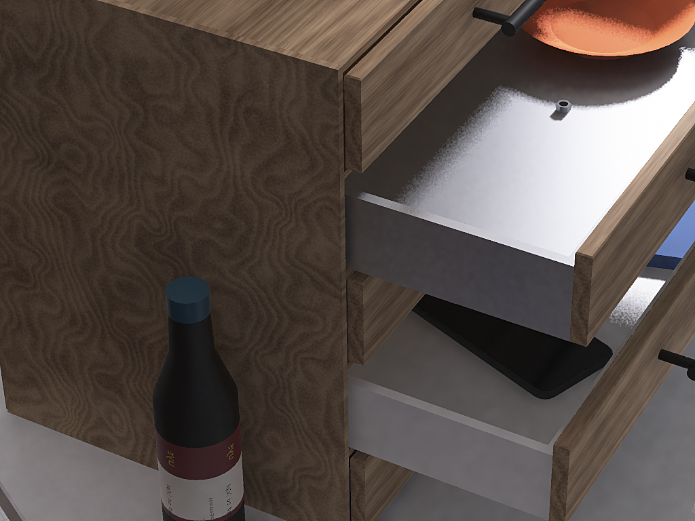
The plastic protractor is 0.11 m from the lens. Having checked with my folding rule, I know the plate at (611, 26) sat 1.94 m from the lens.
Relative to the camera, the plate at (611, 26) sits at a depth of 1.94 m.
